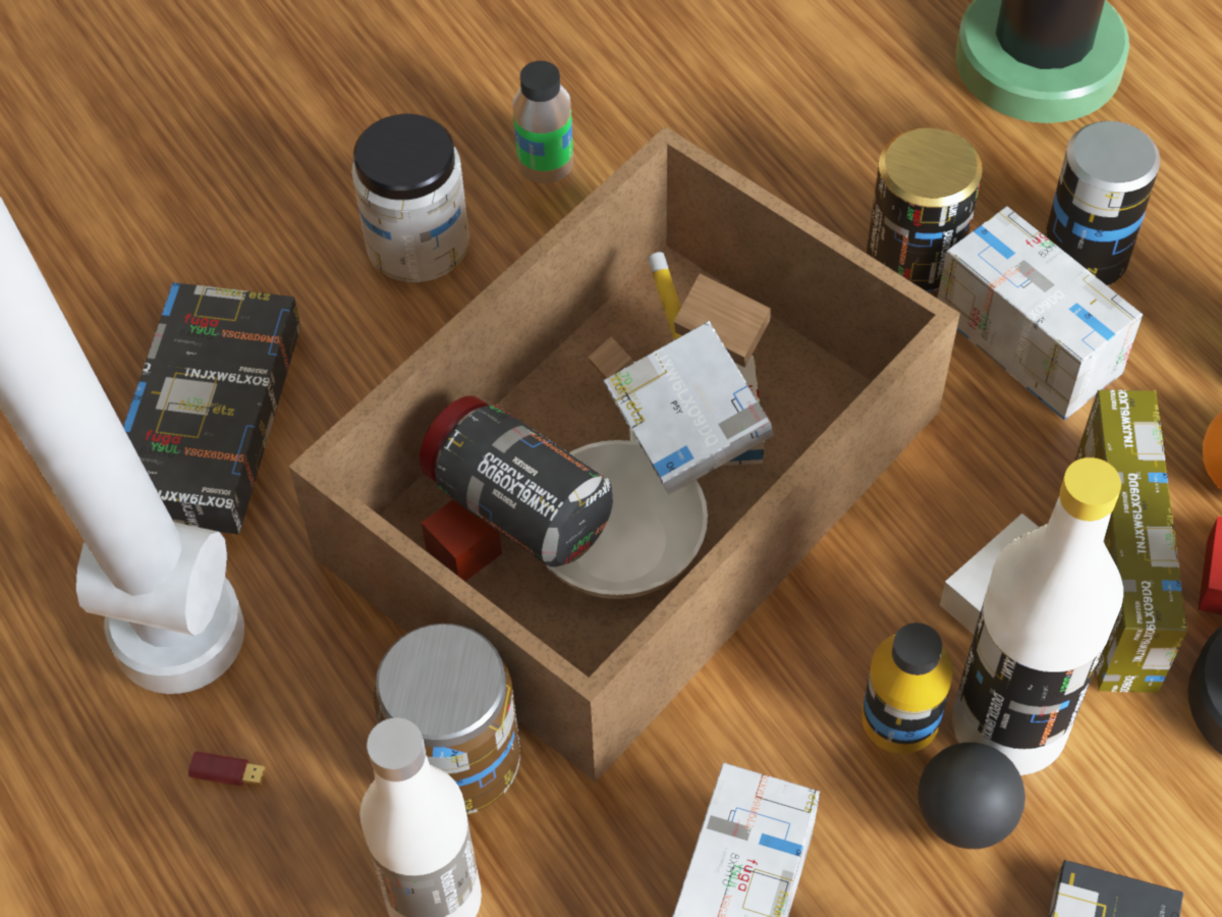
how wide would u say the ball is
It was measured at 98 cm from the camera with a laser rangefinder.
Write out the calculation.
Distance from the camera ≈ 98.0 cm (your figure)
Endpoints: (933, 757), (1009, 833)
Span in pixels = √((1009 − 933)² + (833 − 757)²) = 107 px
Focal length ≈ 2040 px
True span = distance from the camera × span in pixels / focal length = 98.0 × 107 / 2040 = 5.1 cm
